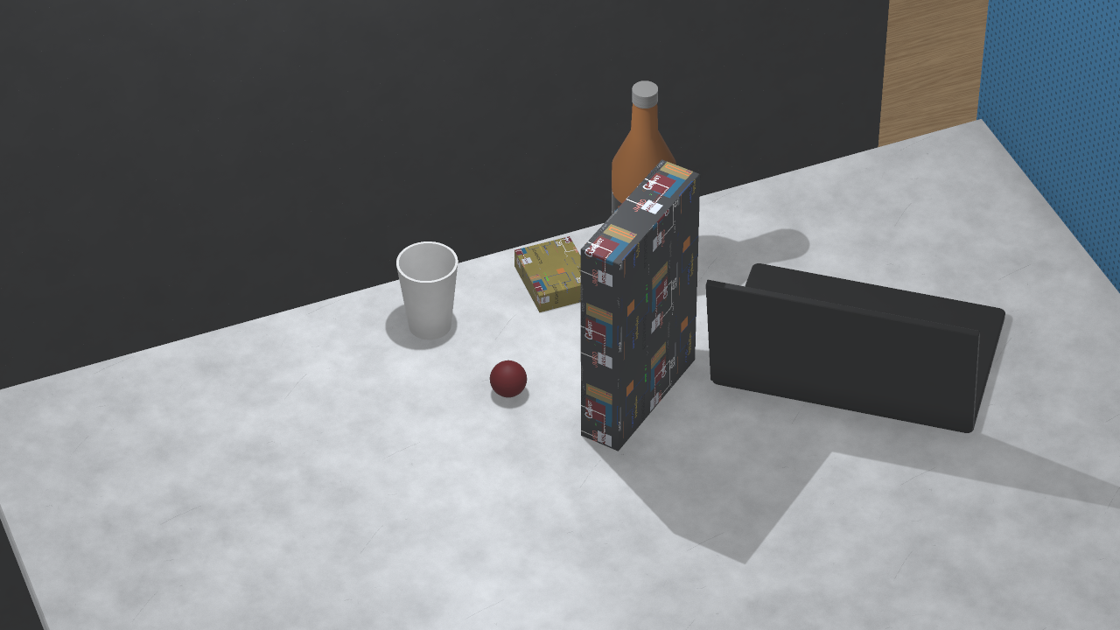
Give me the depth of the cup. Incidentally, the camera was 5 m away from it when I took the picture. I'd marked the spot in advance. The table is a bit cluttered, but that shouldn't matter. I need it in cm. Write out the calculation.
Distance ≈ 500.0 cm (from the question)
So the depth is 500.0 cm.
